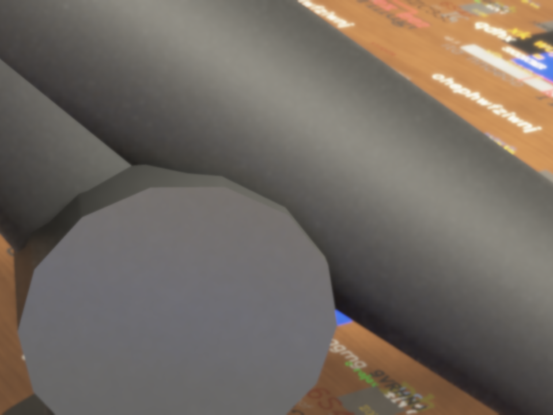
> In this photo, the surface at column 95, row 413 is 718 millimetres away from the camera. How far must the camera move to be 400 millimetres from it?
318 millimetres
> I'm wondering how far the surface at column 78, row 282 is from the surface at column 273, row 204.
87 millimetres
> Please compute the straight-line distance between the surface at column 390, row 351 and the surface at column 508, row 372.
282 millimetres
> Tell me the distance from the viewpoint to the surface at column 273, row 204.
691 millimetres
